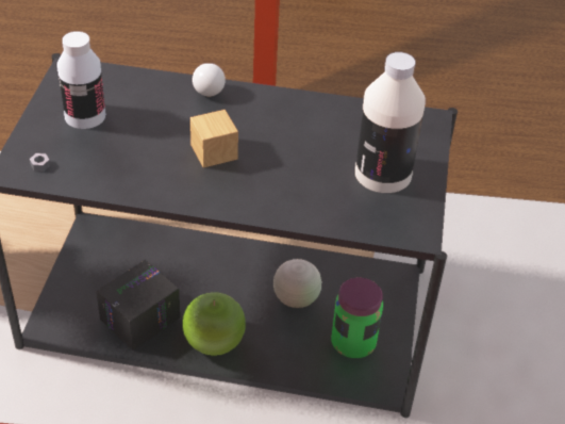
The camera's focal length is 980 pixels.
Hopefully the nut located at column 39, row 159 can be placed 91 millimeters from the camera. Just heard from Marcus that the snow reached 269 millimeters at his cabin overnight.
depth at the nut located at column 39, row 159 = 1132 millimeters.
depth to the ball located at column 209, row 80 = 1206 millimeters.
